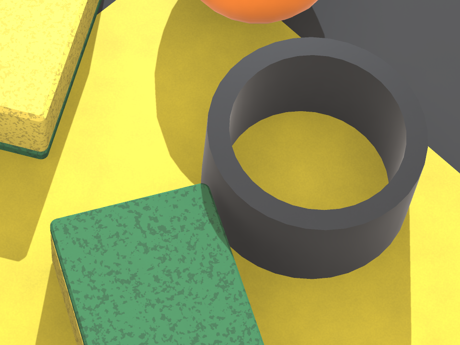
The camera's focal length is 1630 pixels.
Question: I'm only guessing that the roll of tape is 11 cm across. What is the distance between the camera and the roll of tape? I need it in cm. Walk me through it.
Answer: Actual size ~ 9.1 cm
Endpoints: (206, 133), (417, 182)
Size in the image = sqrt((417 - 206)**2 + (182 - 133)**2) = 217 px
Depth = focal length * actual size / size in the image = 1630 * 9.1 / 217 = 68.4 cm
